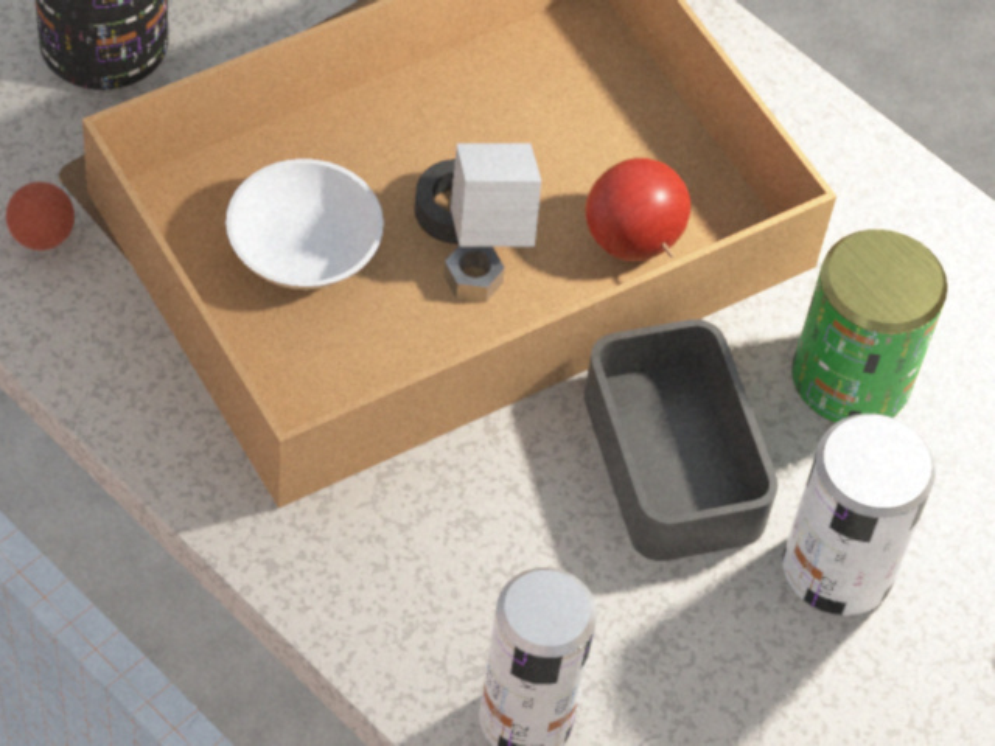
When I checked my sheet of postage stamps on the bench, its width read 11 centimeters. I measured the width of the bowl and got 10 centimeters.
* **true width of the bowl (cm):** 10
